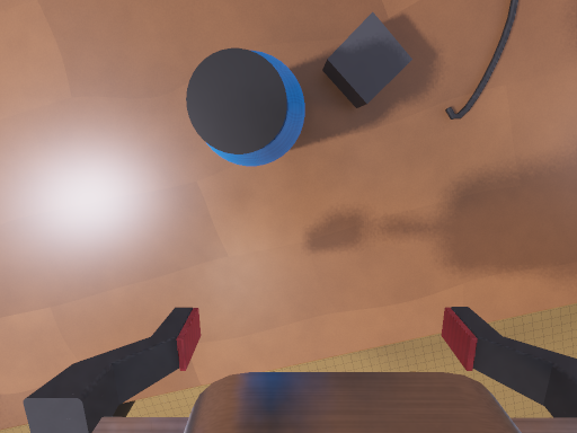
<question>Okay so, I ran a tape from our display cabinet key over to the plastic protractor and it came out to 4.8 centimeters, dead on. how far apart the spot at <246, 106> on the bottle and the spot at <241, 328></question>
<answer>About 17 centimeters.</answer>
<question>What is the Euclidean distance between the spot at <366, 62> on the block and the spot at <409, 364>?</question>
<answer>About 123.4 centimeters.</answer>
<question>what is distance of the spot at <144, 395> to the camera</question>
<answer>About 24.2 centimeters.</answer>
